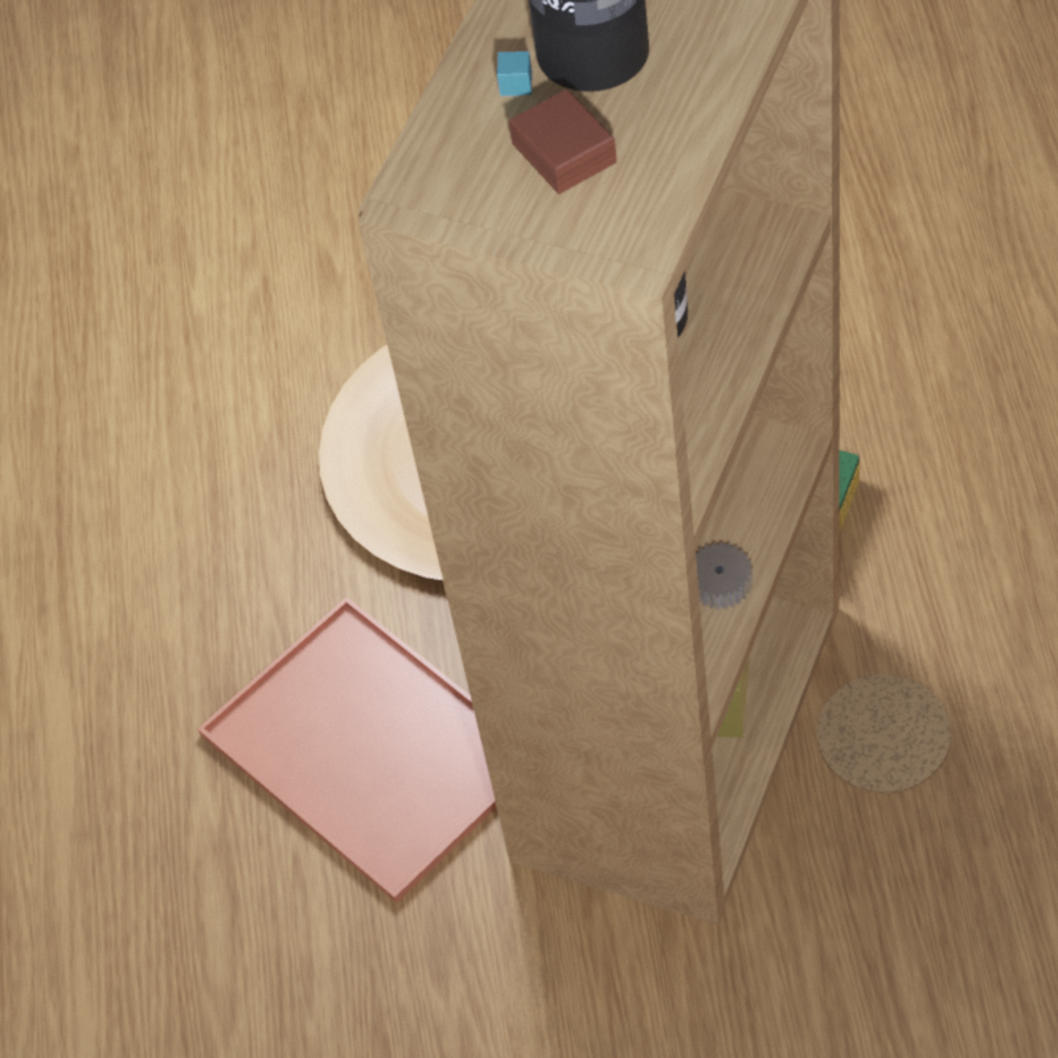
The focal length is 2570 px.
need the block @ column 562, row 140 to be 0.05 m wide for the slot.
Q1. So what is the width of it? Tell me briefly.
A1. Maybe 0.04 m.

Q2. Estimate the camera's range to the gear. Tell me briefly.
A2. 1.71 m.

